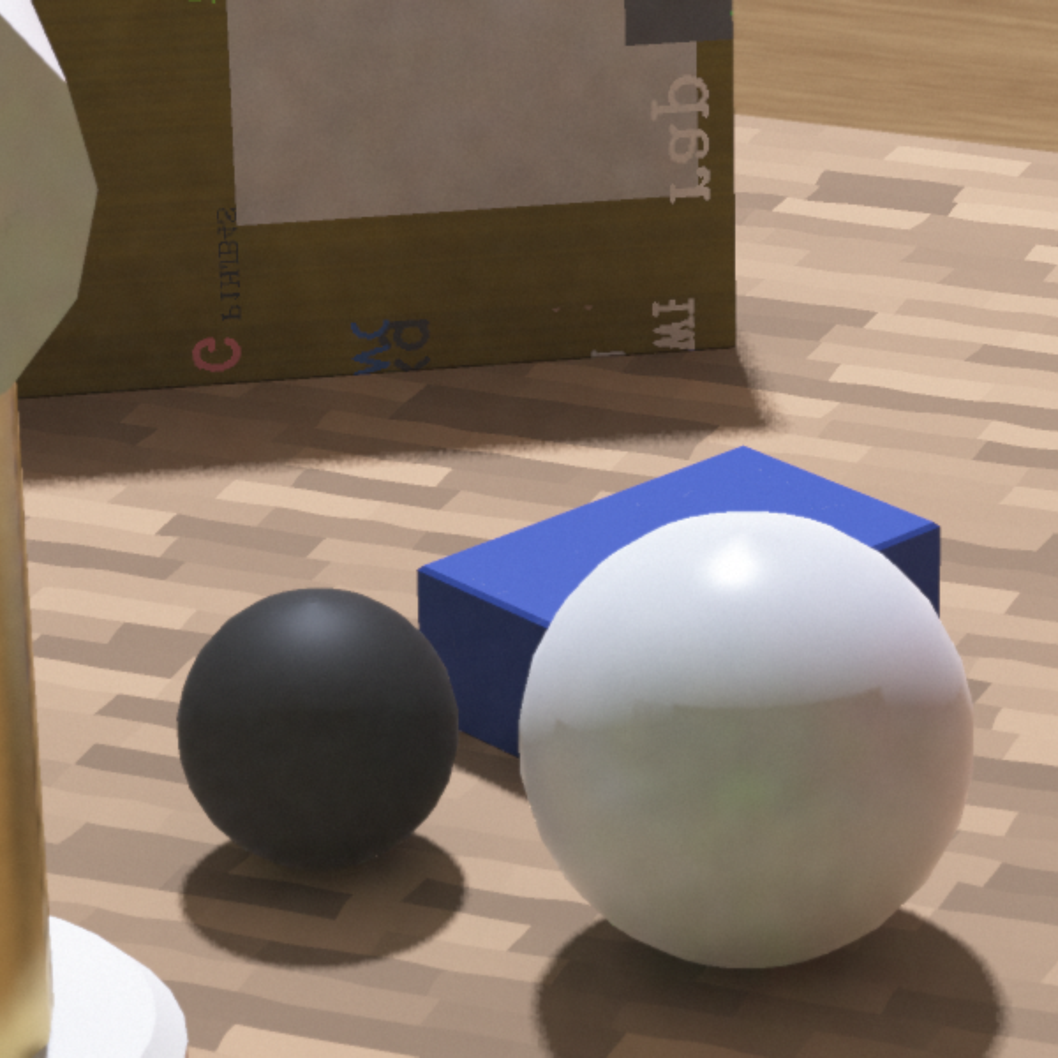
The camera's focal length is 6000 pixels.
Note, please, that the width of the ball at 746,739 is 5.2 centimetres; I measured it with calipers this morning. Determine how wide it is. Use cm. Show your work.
Actual size ≈ 5.2 cm (your figure)
No estimate is needed, so the answer is 5.2 cm.
